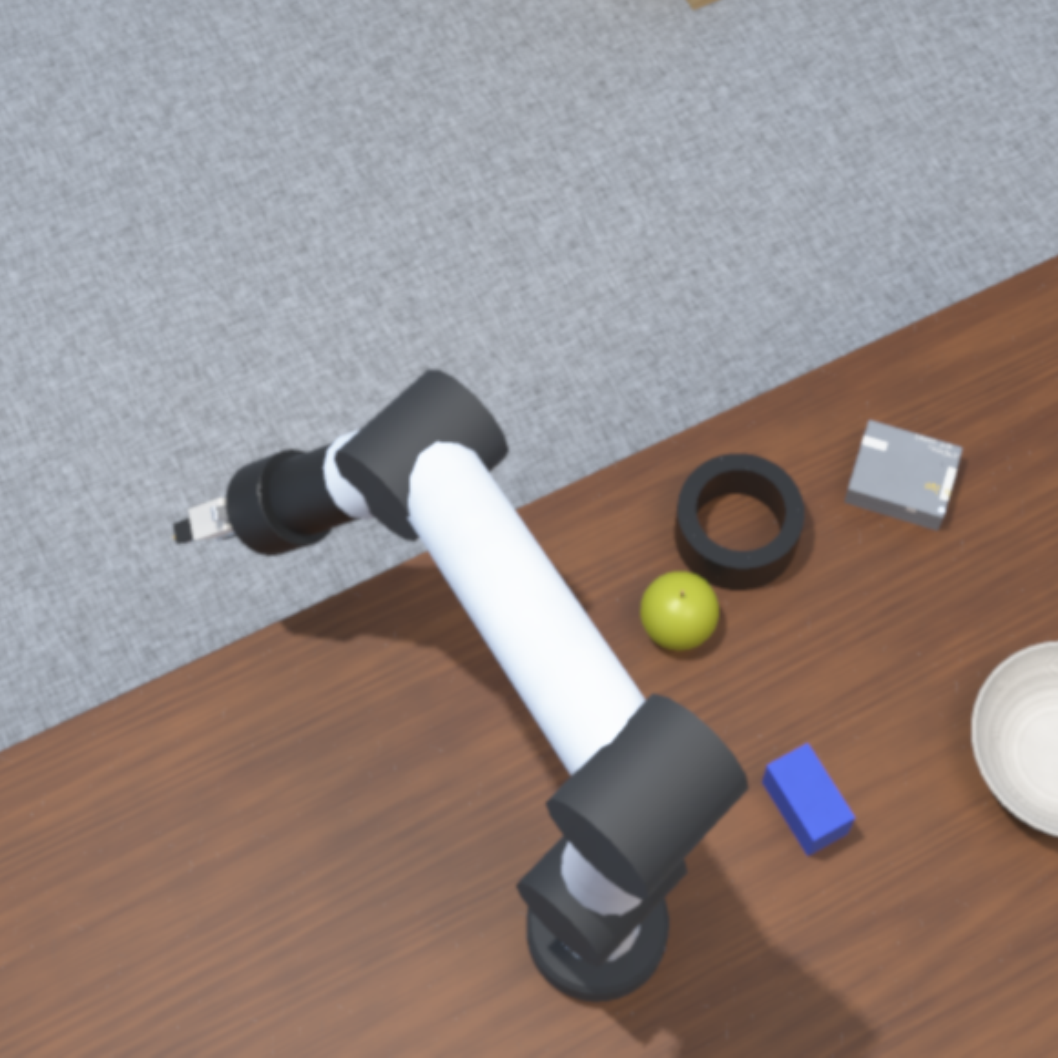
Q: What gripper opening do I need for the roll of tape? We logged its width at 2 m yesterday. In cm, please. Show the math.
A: 2 m can't be right, so I'll go by the picture.
Depth ~ 174.4 cm
Opposite edges: (675, 521), (803, 521)
Apparent size = 803 - 675 = 128 px
Focal length ~ 2080 px
Real size = depth * apparent size / focal length = 174.4 * 128 / 2080 = 10.7 cm
